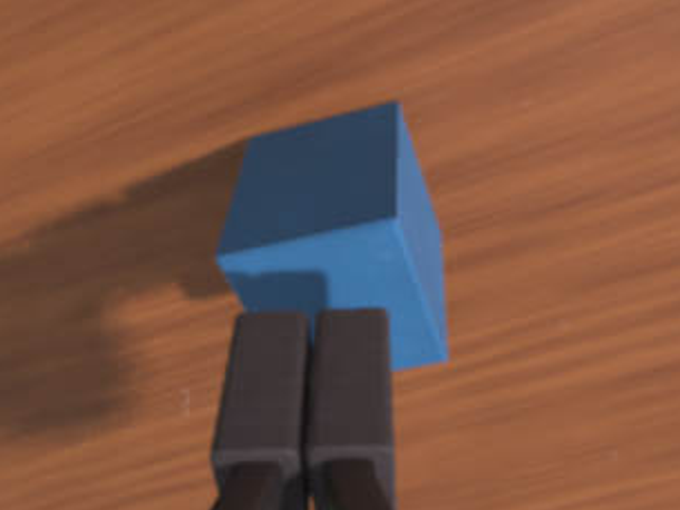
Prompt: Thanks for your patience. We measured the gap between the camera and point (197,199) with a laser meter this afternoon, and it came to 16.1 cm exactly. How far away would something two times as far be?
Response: Going by the figure you gave, it's 32.2 cm.

